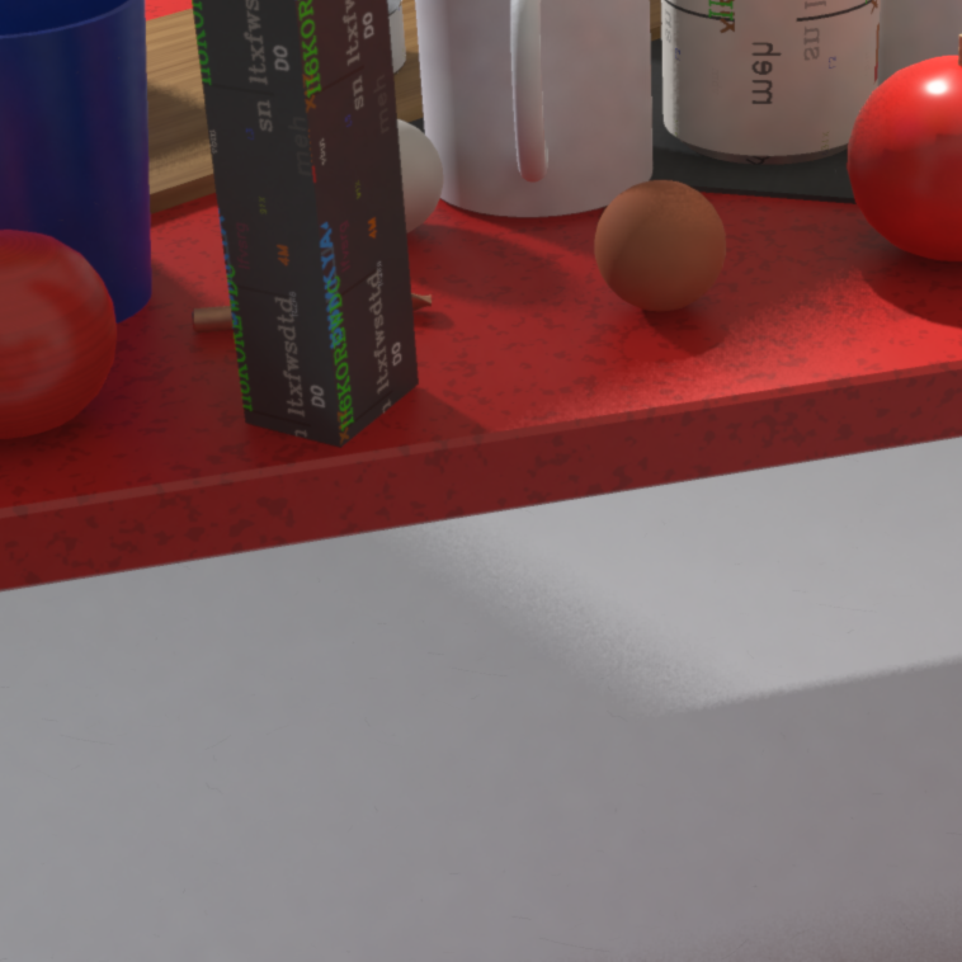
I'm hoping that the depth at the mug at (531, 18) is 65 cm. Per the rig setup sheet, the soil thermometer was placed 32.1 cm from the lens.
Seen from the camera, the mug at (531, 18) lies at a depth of 65.8 cm.
